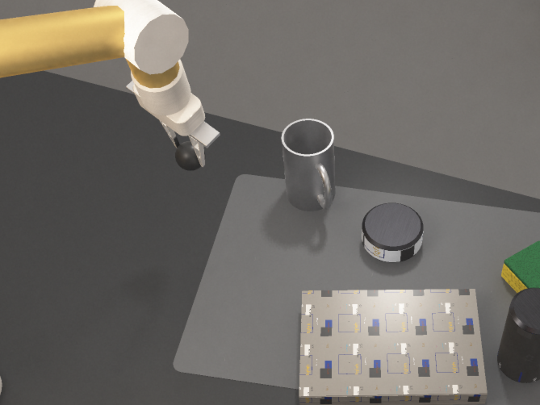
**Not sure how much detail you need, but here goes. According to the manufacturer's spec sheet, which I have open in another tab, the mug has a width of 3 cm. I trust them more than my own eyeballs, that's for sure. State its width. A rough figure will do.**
3 cm

